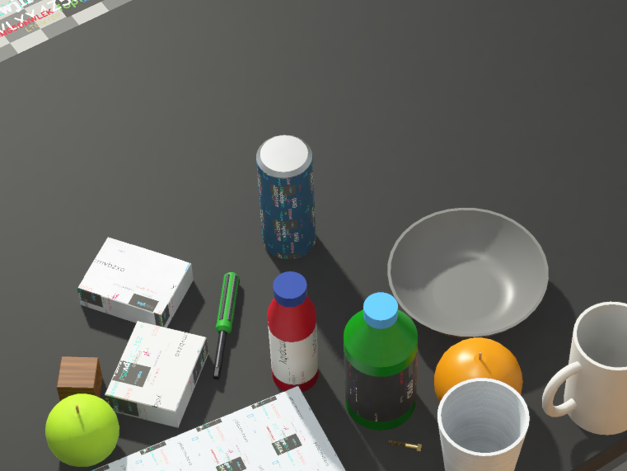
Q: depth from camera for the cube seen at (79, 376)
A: 1.72m
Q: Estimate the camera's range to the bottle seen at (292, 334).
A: 1.67m
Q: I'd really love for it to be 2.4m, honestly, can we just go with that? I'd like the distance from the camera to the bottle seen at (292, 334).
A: 1.67m
